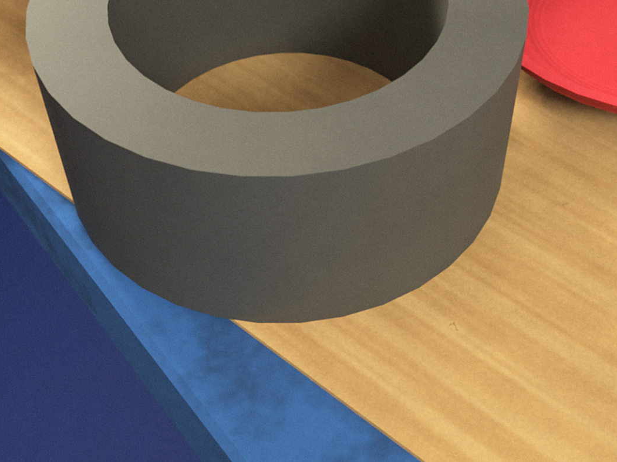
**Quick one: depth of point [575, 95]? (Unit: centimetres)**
25 centimetres.

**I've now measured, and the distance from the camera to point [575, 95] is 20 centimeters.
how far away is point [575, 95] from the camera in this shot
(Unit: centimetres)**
20 centimetres.

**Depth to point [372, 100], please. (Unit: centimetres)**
16.5 centimetres.

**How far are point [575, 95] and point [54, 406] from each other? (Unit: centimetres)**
85.3 centimetres.

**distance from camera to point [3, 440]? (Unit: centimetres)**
95.5 centimetres.

